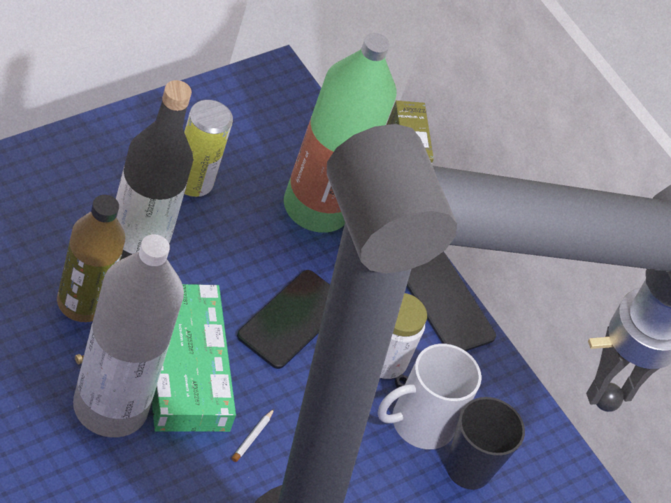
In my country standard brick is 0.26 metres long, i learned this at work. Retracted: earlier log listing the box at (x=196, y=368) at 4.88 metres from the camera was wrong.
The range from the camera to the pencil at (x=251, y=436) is 2.54 metres.
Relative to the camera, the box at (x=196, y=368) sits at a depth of 2.54 metres.
